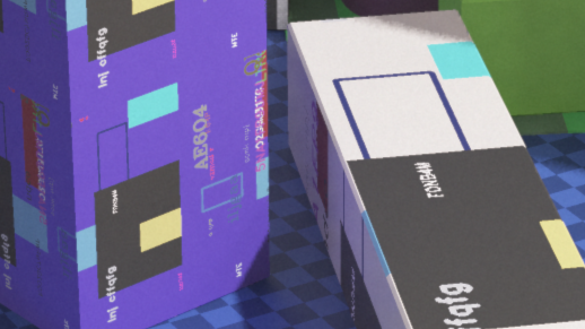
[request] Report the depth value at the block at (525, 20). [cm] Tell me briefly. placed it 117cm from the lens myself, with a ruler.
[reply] That's given as 117 centimetres.
